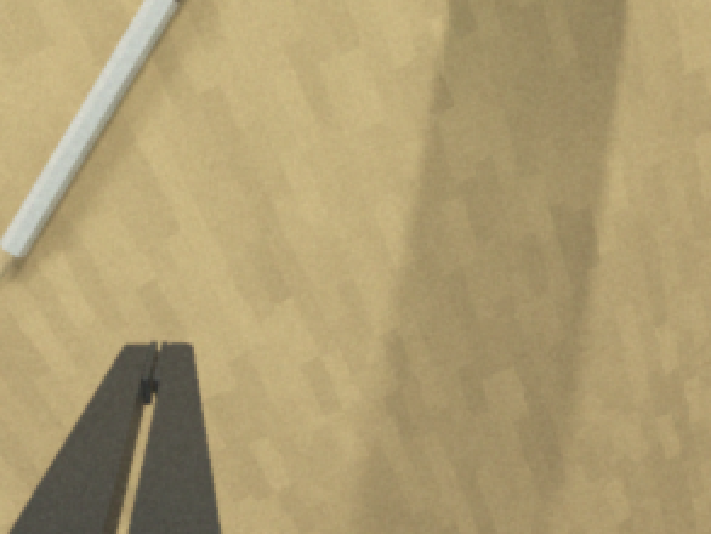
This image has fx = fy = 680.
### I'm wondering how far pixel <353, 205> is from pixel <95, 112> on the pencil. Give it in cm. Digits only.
11.3

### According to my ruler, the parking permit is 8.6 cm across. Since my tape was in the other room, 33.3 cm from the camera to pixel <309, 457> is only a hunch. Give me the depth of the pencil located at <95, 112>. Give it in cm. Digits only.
23.8

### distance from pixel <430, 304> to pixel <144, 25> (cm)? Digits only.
17.6

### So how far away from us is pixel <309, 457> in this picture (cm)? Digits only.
33

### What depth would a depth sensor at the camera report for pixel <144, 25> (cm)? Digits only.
23.5

